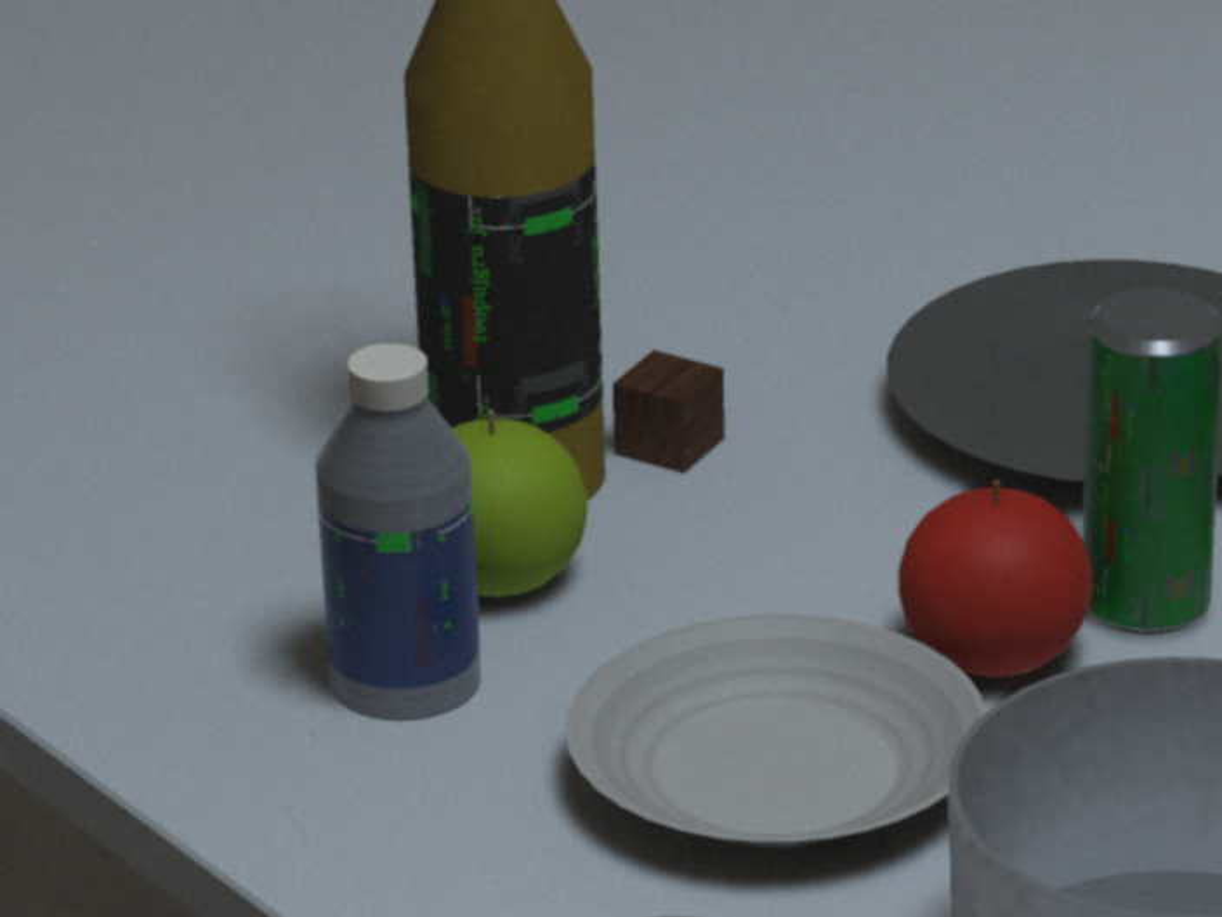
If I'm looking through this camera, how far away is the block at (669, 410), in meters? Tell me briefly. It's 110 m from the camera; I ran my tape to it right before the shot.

That 110 m doesn't fit this picture. I'd estimate 2.2 m.

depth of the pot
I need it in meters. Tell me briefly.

Somewhere near 1.9 m.

